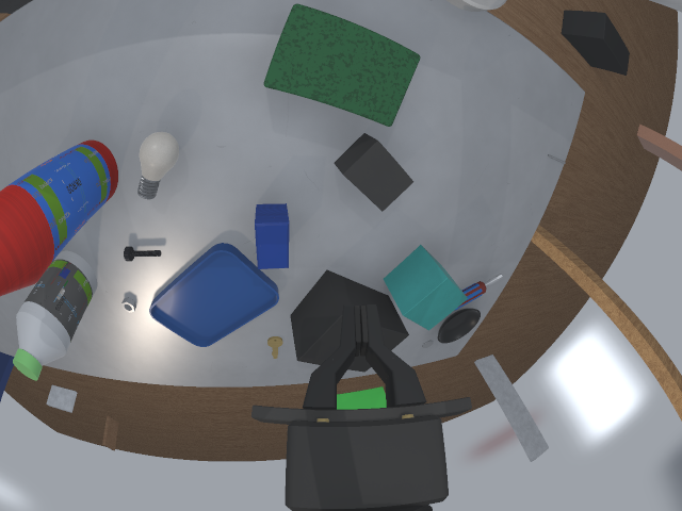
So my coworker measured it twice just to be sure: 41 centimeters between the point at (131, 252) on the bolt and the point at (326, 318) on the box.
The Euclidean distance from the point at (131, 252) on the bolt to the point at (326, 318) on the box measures 41 centimeters.
